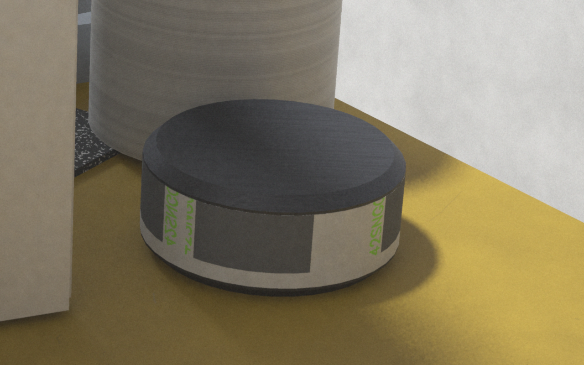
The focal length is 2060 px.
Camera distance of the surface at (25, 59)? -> Approximately 58 centimetres
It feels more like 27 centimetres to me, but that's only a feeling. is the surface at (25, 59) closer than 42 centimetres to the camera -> No
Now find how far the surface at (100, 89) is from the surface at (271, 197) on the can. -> Approximately 13 centimetres
